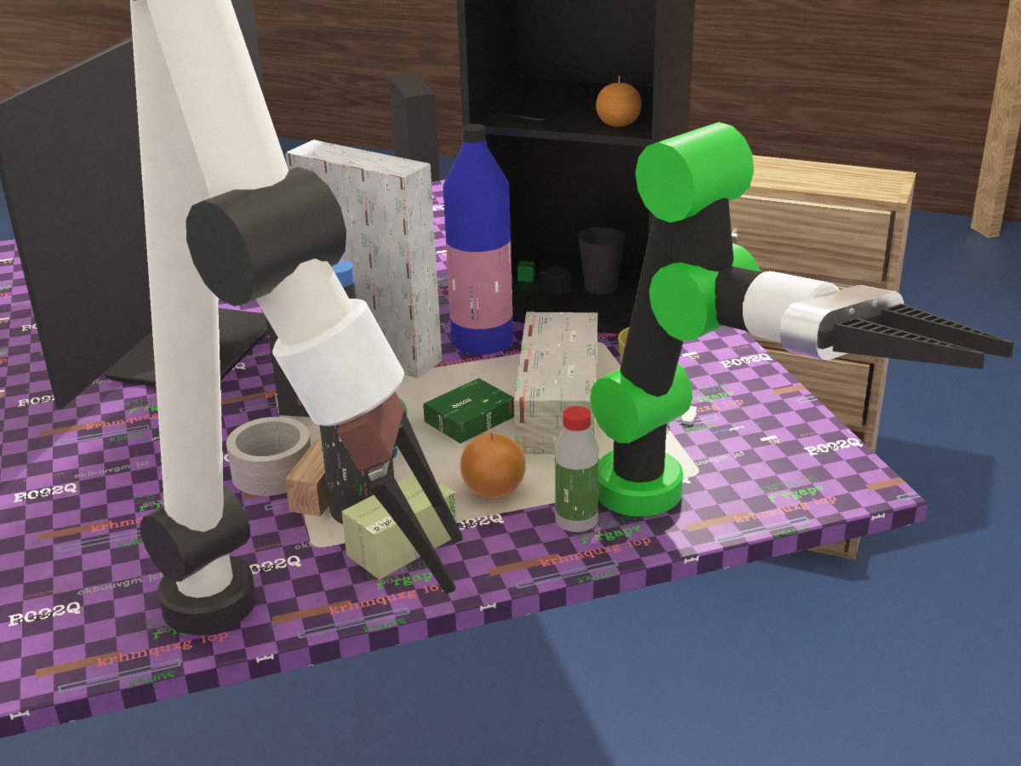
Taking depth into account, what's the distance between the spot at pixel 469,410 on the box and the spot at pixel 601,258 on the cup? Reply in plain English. I get 1.3 feet.
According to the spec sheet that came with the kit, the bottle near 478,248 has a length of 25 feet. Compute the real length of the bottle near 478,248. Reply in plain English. I think there's been a mix-up: it looks like 1 foot, not 25 feet.
